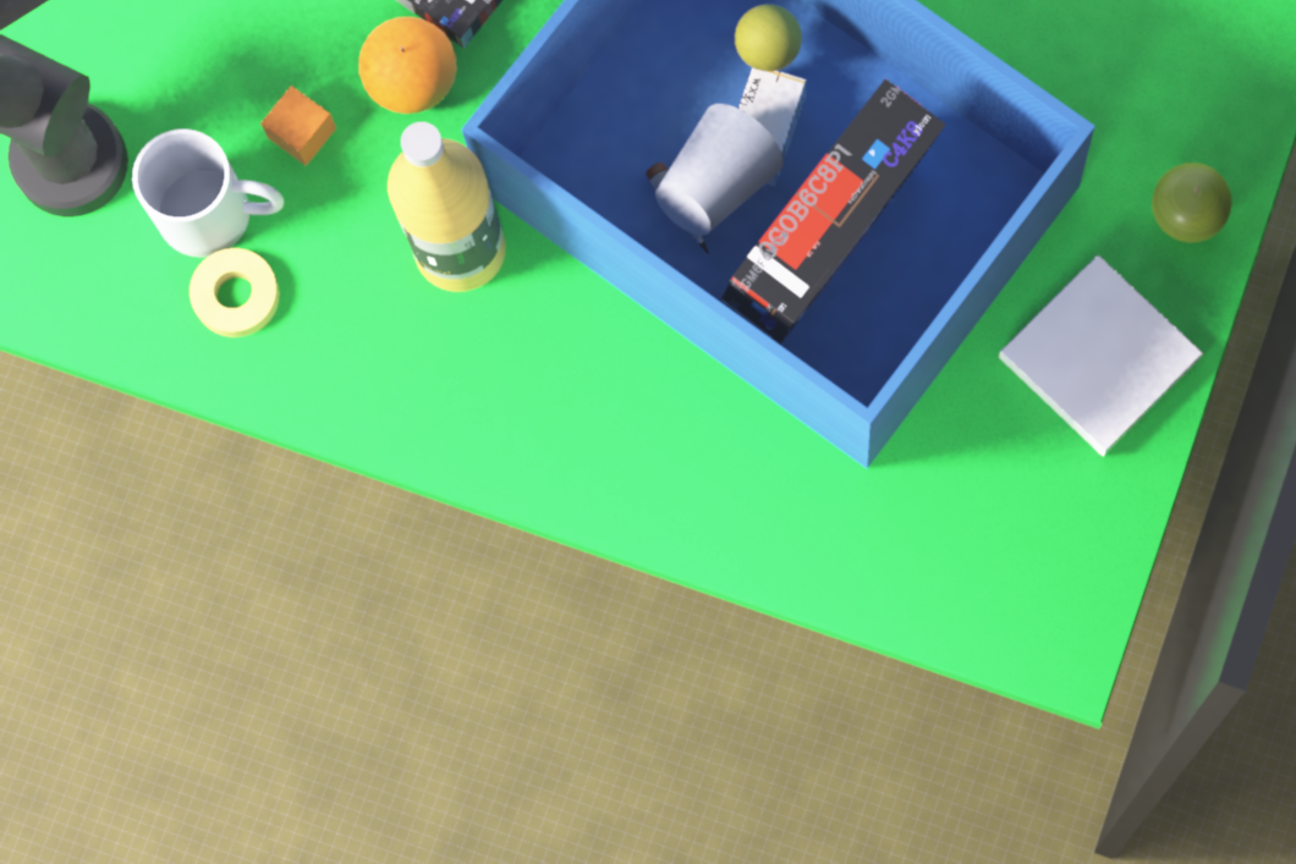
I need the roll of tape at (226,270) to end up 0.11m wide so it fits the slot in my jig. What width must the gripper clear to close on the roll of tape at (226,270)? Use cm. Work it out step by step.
Depth: about 297.4 cm
Edge pixels: (199, 316), (270, 269)
Apparent size = sqrt((270 - 199)^2 + (316 - 269)^2) = 85 px
Focal length: about 3620 px
Real size = depth * apparent size / focal length = 297.4 * 85 / 3620 = 7.0 cm
